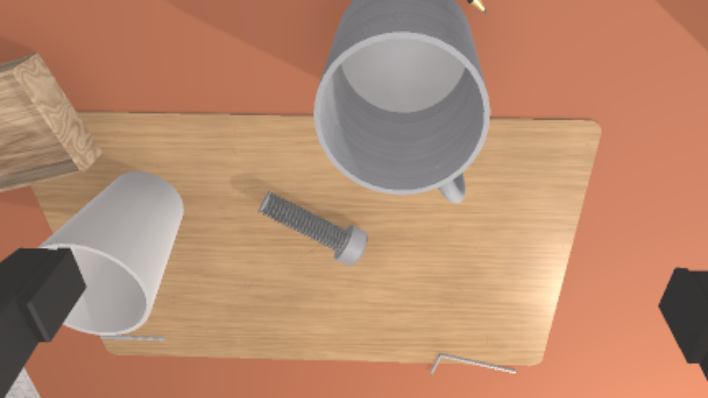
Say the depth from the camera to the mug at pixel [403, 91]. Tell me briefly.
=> 387 mm, roughly.
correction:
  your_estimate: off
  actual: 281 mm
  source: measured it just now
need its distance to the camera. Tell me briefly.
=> Depth: 281 mm.
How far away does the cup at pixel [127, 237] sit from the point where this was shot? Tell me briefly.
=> Depth: 273 mm.
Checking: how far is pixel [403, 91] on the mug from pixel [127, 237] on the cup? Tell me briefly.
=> 151 mm
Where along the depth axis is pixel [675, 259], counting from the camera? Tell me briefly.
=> 330 mm from the camera.
